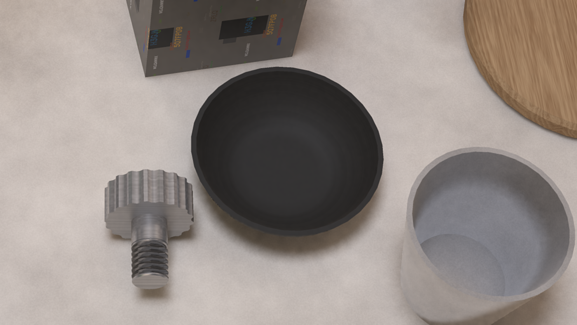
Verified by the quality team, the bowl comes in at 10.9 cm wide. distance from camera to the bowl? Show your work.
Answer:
Actual size = 10.9 cm, as given
Edge pixels: (191, 132), (382, 171)
Apparent size = √((382 - 191)² + (171 - 132)²) = 195 px
Focal length ≈ 1330 px
Depth = focal length × actual size / apparent size = 1330 × 10.9 / 195 = 74.3 cm
